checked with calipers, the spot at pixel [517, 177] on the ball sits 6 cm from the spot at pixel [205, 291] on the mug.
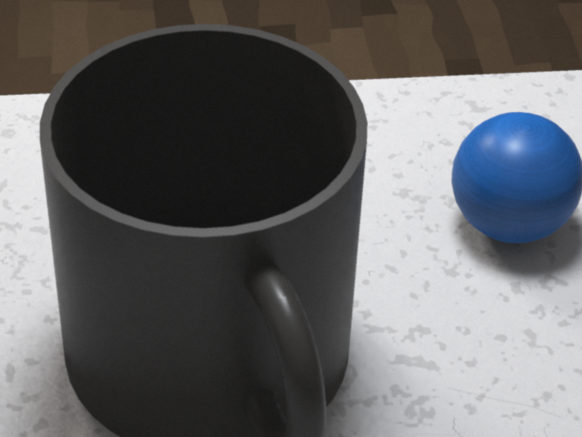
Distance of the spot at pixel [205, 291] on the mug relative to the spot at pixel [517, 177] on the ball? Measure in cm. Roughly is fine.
6 cm.
